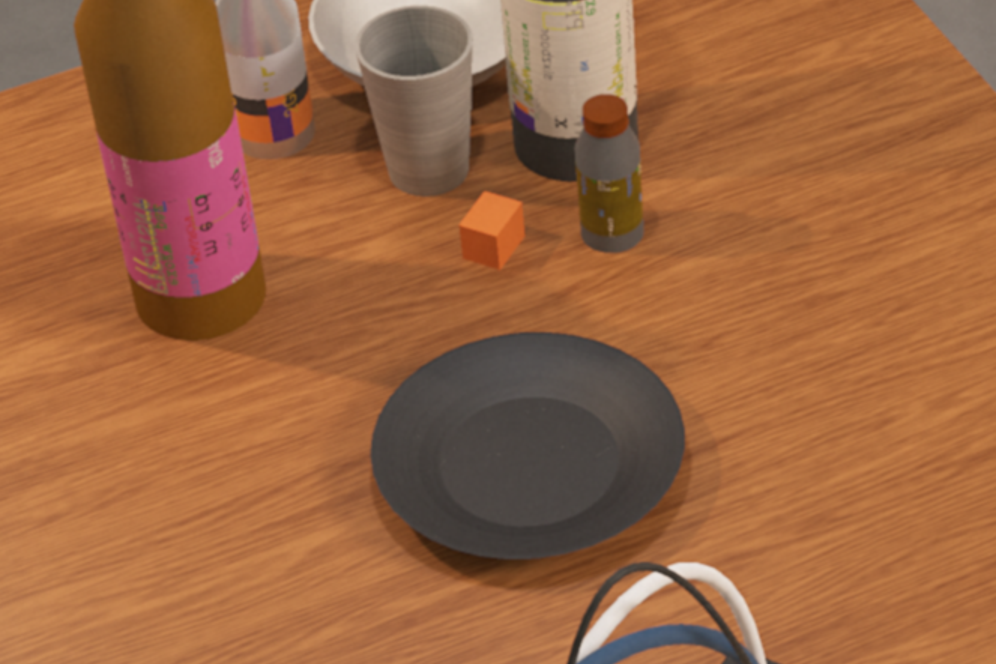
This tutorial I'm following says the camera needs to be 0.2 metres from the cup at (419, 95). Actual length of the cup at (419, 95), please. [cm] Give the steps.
Distance ≈ 206.3 cm
Edges: (413, 5), (413, 194)
Size in the image = 194 - 5 = 189 px
Focal length ≈ 3020 px
Real size = distance * size in the image / focal length = 206.3 * 189 / 3020 = 12.9 cm
